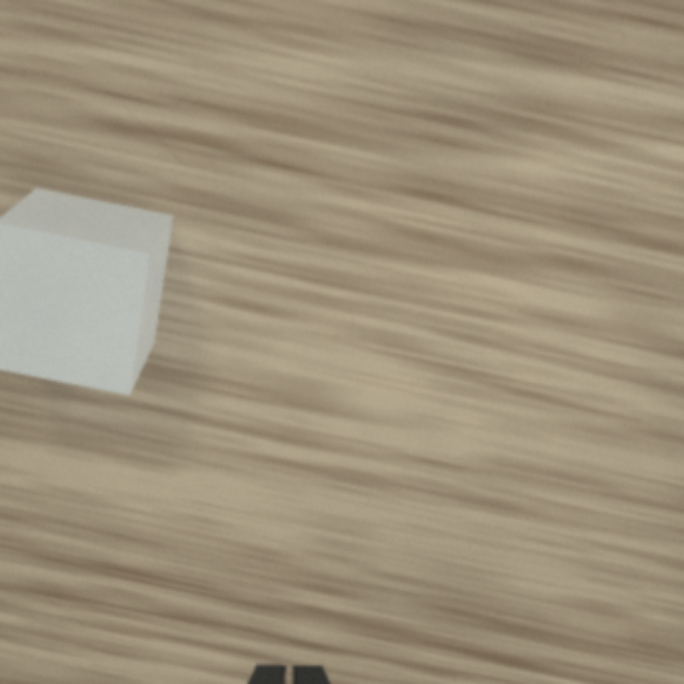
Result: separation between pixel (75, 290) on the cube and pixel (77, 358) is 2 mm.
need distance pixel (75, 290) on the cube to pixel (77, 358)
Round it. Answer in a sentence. Roughly 2 centimetres. The 2 mm figure must have the wrong number or unit.
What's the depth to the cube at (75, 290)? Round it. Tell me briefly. About 27 centimetres from the camera.
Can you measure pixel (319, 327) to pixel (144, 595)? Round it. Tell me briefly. Somewhere around 11 centimetres.
